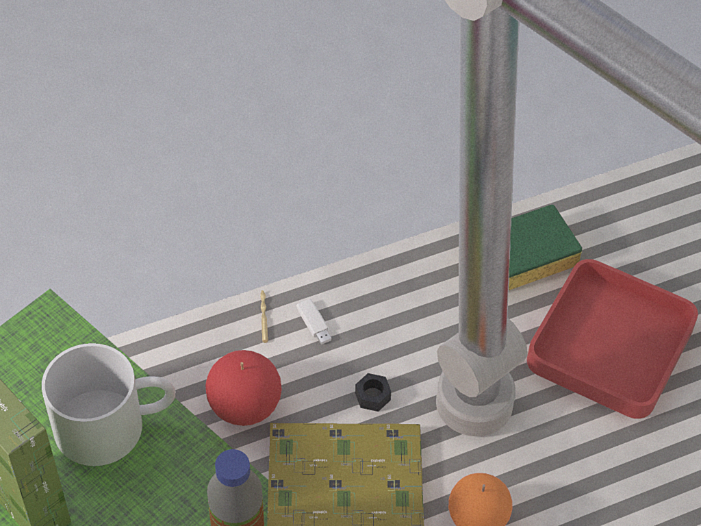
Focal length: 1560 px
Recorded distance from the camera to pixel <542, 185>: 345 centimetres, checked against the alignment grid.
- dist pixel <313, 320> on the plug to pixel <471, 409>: 23 centimetres
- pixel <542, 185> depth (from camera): 345 centimetres
